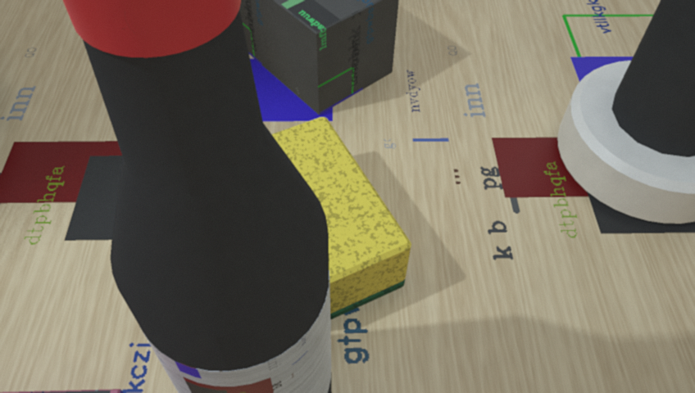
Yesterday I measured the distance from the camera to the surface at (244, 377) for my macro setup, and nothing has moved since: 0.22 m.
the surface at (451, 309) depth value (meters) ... 0.388
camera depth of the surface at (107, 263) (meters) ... 0.405
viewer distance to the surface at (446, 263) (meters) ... 0.409
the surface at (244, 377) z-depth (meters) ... 0.22
